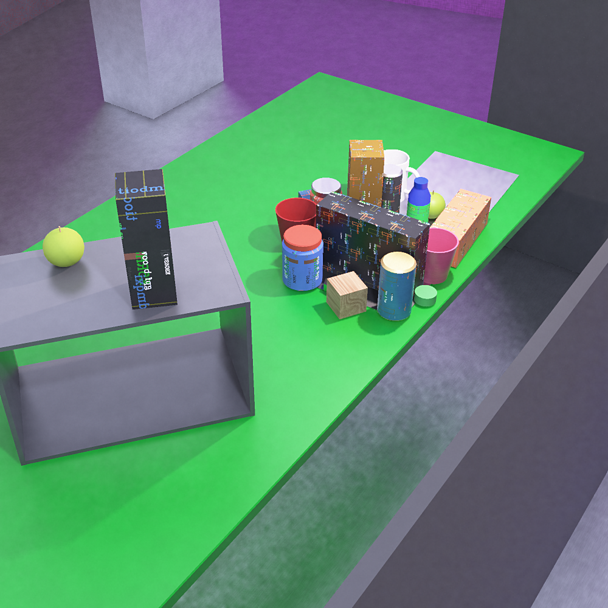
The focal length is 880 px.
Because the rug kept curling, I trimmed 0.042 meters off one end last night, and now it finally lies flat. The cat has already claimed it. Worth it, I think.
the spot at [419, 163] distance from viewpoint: 2.16 meters.
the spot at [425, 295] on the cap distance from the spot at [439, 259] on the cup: 0.08 meters.
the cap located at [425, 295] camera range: 1.72 meters.
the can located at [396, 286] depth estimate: 1.63 meters.
